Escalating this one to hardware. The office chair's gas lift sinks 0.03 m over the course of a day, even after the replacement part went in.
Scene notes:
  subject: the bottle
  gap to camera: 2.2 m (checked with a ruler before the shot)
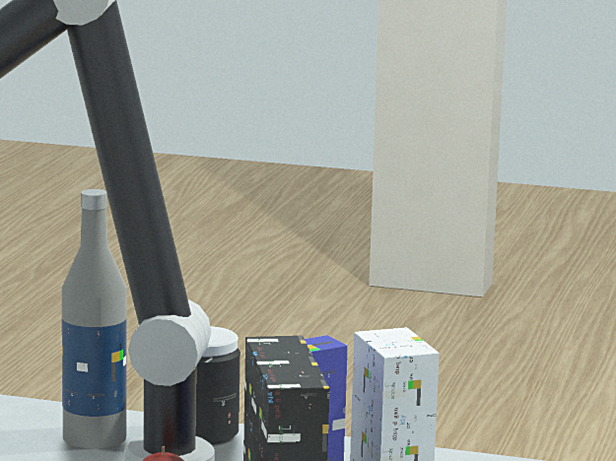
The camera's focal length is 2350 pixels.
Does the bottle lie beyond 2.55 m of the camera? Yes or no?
no
